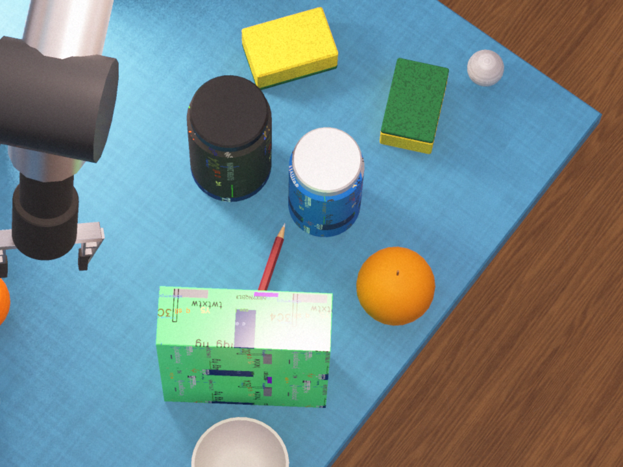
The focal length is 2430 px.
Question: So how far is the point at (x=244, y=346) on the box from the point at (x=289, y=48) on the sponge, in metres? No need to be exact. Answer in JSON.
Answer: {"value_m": 0.4}

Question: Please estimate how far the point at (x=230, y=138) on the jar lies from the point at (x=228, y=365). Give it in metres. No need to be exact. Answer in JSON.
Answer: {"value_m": 0.2}

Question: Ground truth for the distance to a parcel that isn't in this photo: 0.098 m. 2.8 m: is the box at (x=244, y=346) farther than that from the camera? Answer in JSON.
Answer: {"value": false}

